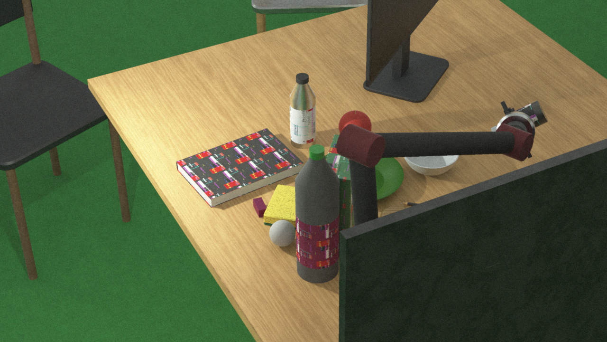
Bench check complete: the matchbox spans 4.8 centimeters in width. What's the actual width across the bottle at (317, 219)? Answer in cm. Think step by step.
Depth ~ 221.9 cm
Endpoints: (295, 213), (338, 213)
Apparent size = 338 - 295 = 43 px
Focal length ~ 1120 px
Actual size = depth * apparent size / focal length = 221.9 * 43 / 1120 = 8.5 cm
